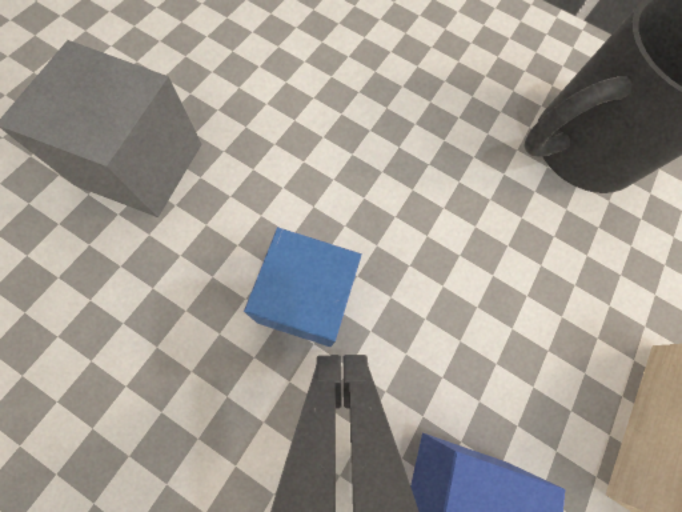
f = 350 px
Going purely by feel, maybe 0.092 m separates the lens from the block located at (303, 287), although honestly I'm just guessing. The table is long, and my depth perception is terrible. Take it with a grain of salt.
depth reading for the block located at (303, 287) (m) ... 0.15
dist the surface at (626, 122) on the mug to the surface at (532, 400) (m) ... 0.148
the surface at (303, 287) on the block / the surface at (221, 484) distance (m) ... 0.098
